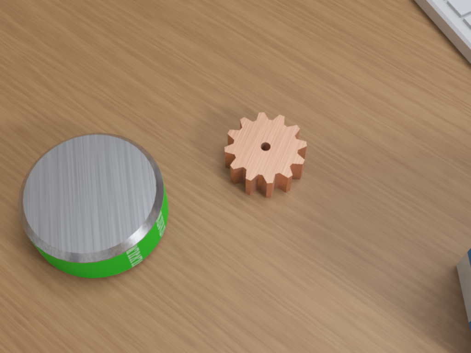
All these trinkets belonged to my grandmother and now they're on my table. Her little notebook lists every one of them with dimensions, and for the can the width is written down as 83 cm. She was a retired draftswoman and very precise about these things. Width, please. That 83 cm doesn't fit this picture. I'd estimate 83 millimetres.
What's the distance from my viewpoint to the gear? Roughly 392 millimetres.
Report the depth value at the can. Roughly 360 millimetres.
